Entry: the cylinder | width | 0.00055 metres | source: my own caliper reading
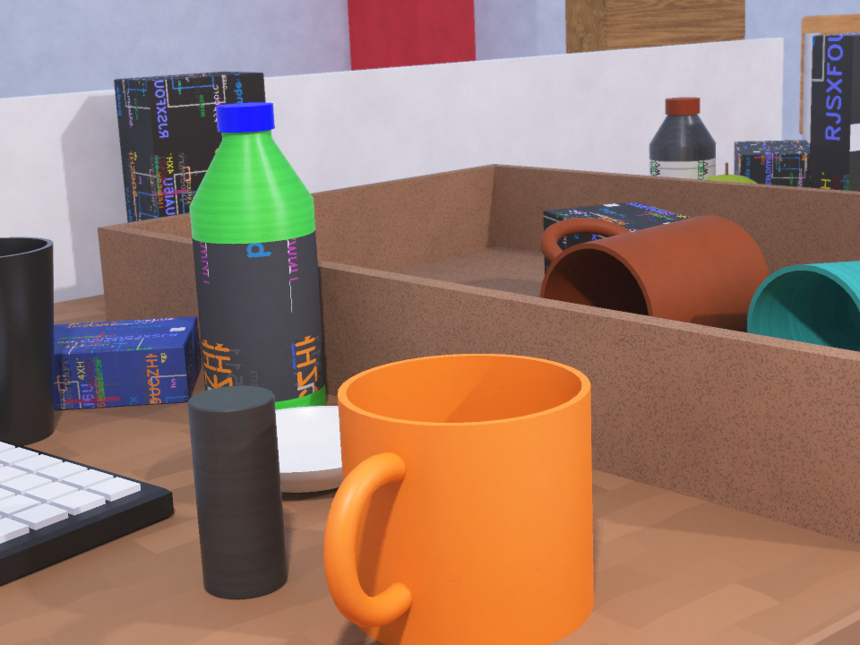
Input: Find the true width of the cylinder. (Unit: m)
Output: About 0.032 metres, going by the photo. Is 0.00055 metres a typo?
